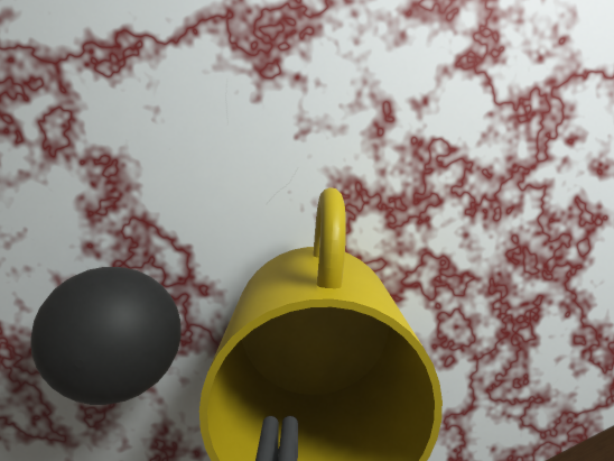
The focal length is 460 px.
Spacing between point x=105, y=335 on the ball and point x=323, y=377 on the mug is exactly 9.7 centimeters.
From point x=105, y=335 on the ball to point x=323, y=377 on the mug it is 9.7 centimeters.
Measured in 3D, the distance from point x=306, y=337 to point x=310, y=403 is 2.9 centimeters.
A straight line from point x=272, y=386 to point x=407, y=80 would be 14.5 centimeters long.
